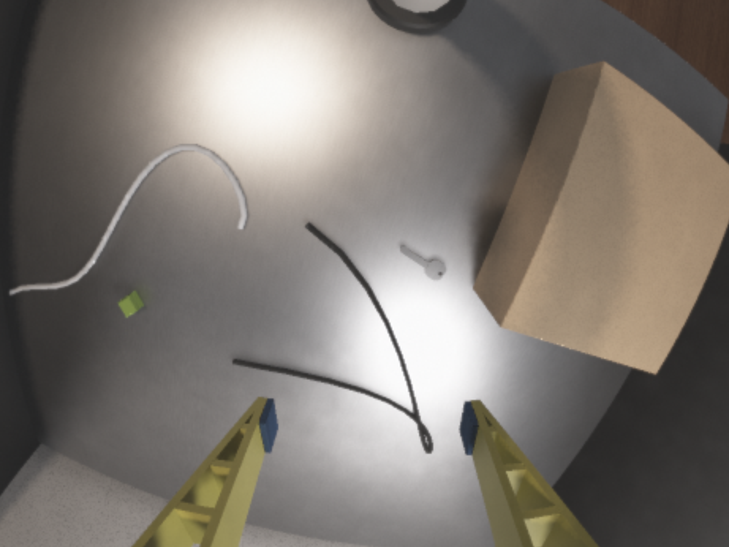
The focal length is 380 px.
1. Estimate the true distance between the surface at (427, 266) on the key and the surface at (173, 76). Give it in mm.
308 mm
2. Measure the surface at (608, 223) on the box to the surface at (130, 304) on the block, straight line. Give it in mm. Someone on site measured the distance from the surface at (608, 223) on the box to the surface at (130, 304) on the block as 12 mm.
That 12 mm doesn't fit this picture. I'd estimate 459 mm.
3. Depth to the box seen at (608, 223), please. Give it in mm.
261 mm
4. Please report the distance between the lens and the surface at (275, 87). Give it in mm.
306 mm
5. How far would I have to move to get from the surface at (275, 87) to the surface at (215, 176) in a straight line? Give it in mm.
99 mm
